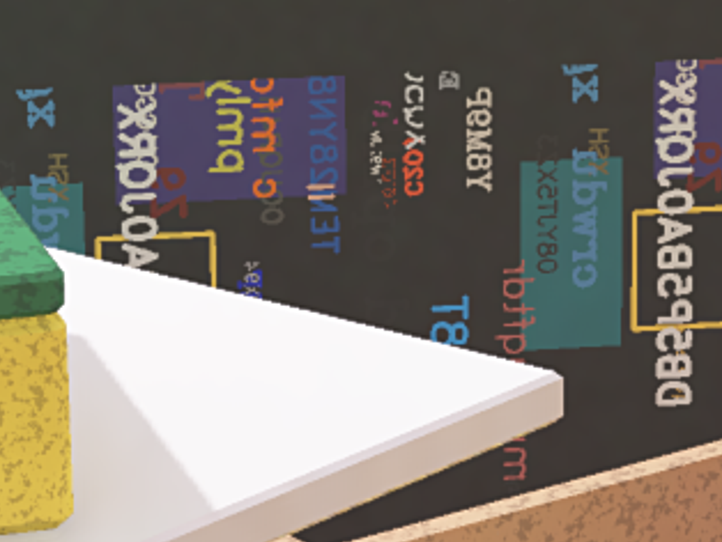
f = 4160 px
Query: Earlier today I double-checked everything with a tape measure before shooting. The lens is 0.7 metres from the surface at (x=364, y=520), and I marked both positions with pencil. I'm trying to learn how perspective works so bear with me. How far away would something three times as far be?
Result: 2.1 metres
